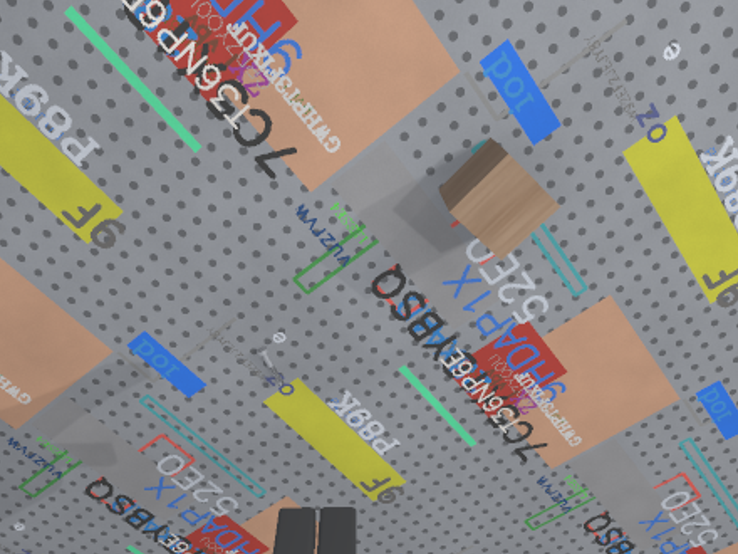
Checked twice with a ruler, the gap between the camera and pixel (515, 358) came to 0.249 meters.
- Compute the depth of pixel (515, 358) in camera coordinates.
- 0.249 meters
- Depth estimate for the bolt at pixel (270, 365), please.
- 0.243 meters
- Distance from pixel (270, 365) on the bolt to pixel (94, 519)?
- 0.143 meters
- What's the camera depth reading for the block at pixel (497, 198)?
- 0.187 meters
